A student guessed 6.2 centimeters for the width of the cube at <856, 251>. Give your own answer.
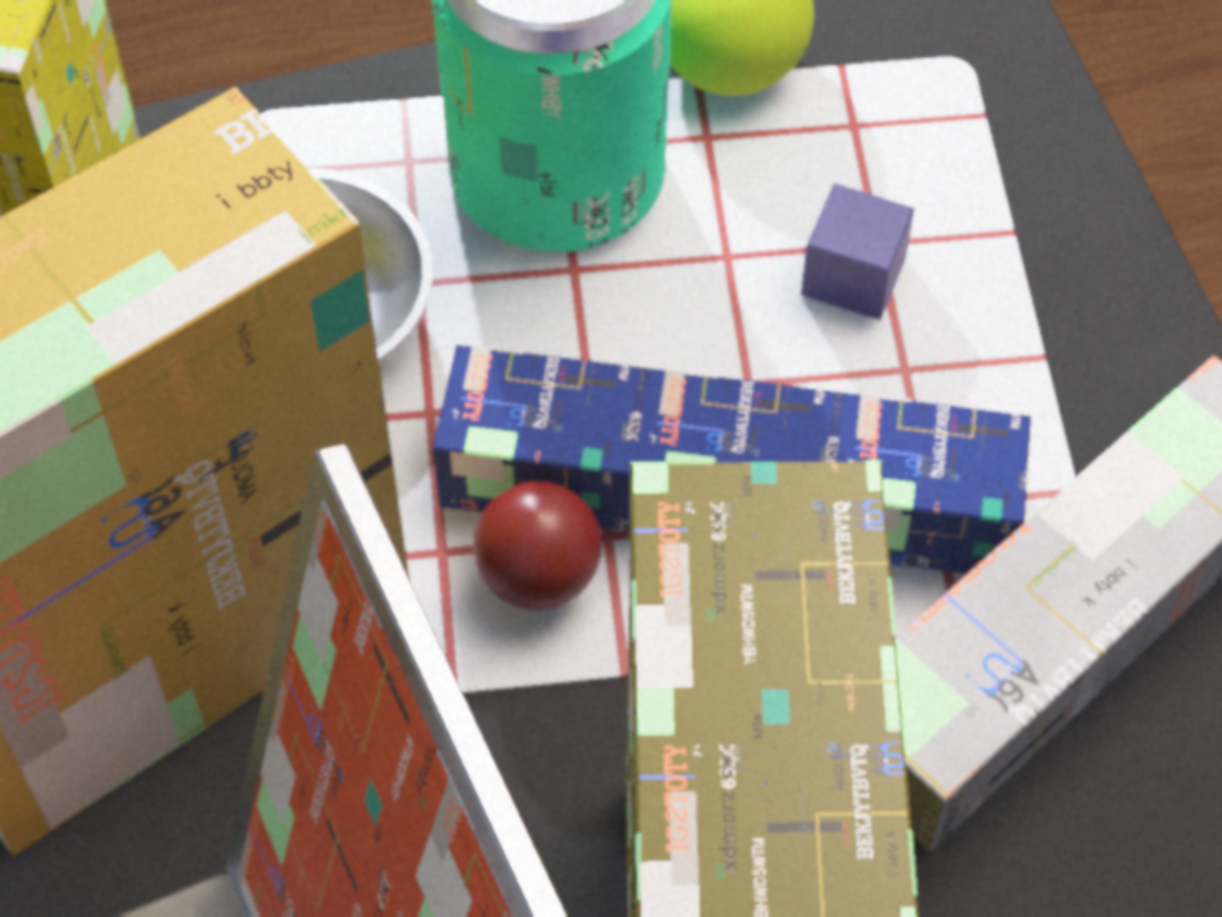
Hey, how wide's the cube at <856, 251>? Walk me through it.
Depth ≈ 86.3 cm
Opposite edges: (811, 236), (901, 265)
Size in pixels = √((901 − 811)² + (265 − 236)²) = 95 px
Focal length ≈ 2420 px
Real size = depth × size in pixels ÷ focal length = 86.3 × 95 ÷ 2420 = 3.4 cm
